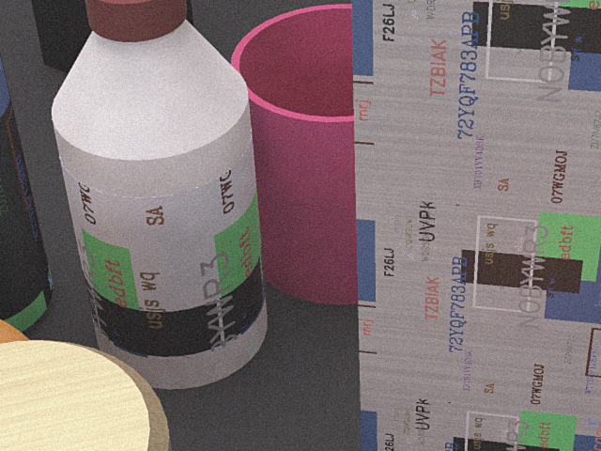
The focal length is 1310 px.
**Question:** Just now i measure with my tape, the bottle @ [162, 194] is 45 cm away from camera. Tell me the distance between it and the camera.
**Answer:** 45 cm.

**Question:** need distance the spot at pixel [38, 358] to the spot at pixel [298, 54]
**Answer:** 24 cm.

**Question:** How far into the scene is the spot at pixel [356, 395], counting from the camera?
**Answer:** 51 cm.

